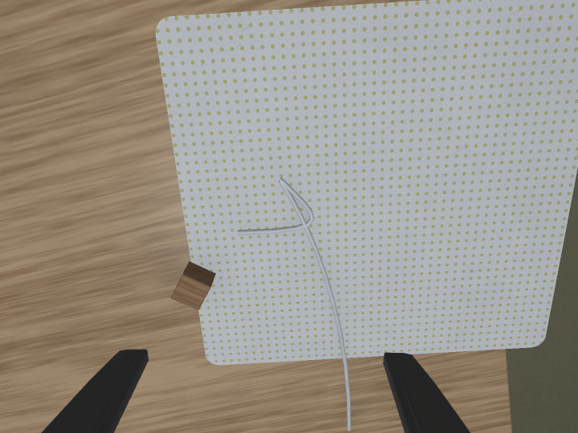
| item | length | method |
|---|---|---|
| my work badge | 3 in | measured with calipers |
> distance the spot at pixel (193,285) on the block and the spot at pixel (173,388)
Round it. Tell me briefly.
Approximately 6 in.
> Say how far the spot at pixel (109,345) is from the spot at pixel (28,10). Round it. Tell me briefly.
About 12 in apart.
